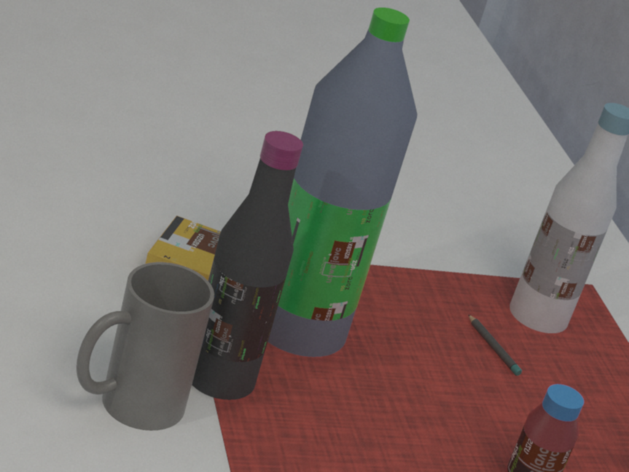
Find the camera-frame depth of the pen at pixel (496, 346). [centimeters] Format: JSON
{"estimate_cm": 133.9}
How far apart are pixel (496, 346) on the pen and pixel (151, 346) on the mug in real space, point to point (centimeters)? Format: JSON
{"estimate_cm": 38.7}
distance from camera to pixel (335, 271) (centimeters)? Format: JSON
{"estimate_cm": 121.7}
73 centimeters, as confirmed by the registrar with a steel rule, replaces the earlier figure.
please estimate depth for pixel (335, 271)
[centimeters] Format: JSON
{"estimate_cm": 73}
